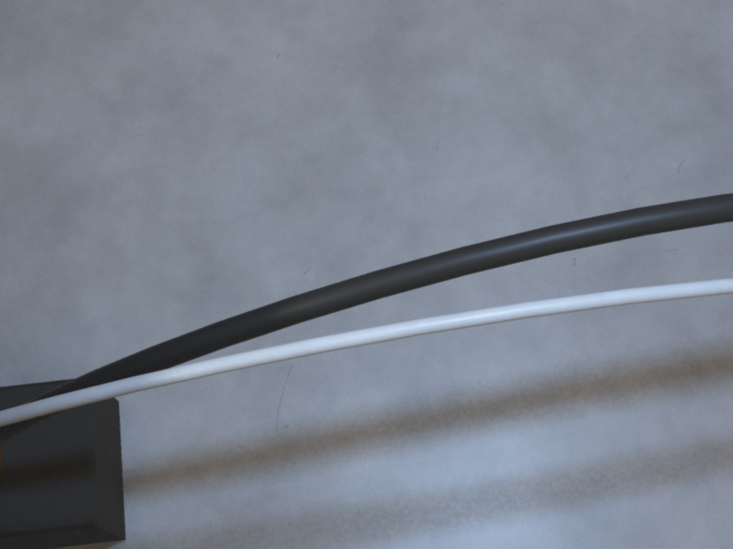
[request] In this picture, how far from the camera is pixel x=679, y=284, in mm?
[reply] 403 millimetres.
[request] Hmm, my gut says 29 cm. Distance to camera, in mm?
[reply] 403 millimetres.
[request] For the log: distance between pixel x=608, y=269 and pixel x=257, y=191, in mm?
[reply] 193 millimetres.
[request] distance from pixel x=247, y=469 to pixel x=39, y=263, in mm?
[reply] 159 millimetres.
